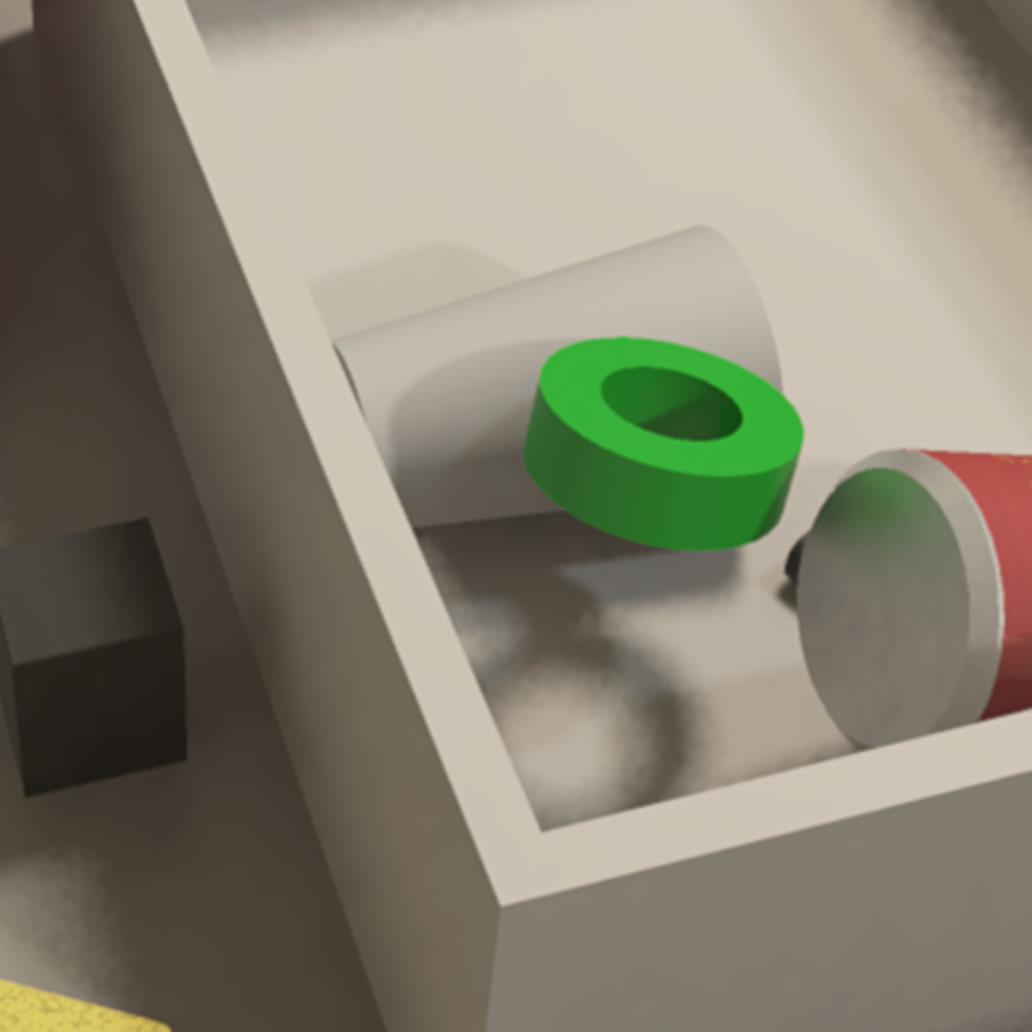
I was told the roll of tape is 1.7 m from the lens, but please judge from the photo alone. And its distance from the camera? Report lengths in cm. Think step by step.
Real size ≈ 5.7 cm
Edge pixels: (532, 411), (792, 476)
Size in the image = √((792 − 532)² + (476 − 411)²) = 268 px
Focal length ≈ 2510 px
Distance from the camera = focal length × real size / size in the image = 2510 × 5.7 / 268 = 53.4 cm
